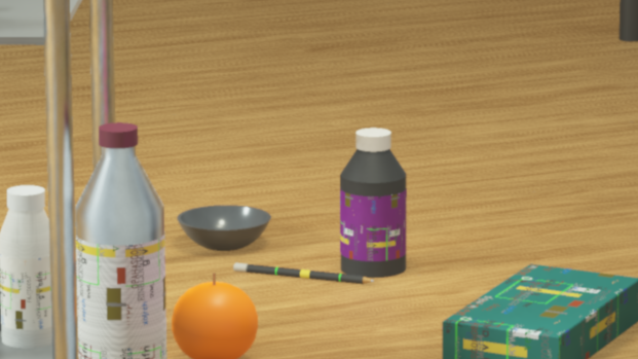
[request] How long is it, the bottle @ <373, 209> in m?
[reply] 0.13 m
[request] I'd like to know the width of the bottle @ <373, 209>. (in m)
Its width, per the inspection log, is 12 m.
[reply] It looks closer to 0.06 m, so I'd double-check that 12 m.
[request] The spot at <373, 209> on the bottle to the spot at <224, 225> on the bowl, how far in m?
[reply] 0.19 m
